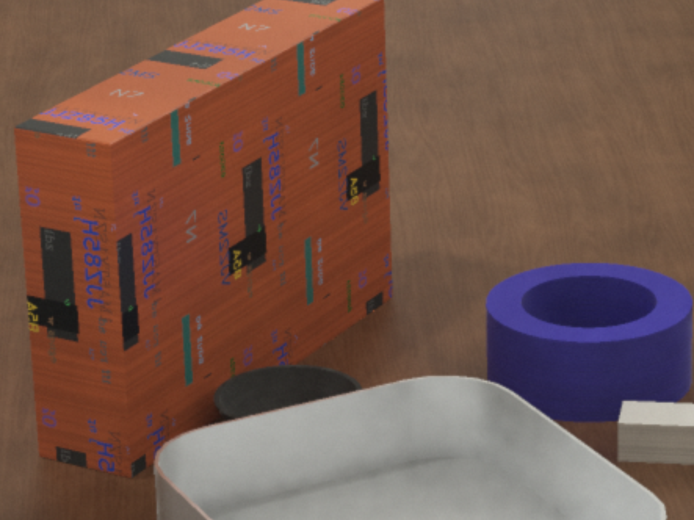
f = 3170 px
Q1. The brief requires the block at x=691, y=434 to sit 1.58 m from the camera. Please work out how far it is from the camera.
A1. About 1.68 m

